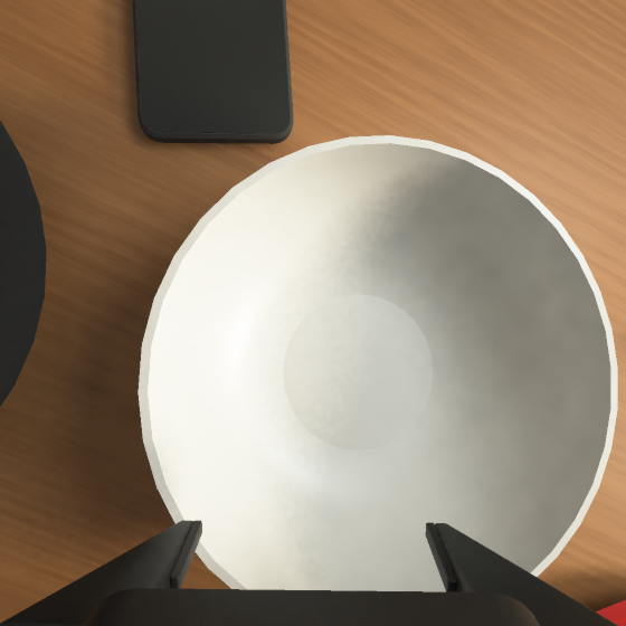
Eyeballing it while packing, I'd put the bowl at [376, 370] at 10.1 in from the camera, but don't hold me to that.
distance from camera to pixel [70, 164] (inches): 8.2
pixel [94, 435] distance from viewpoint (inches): 8
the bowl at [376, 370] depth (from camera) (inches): 8.8
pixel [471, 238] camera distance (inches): 8.4
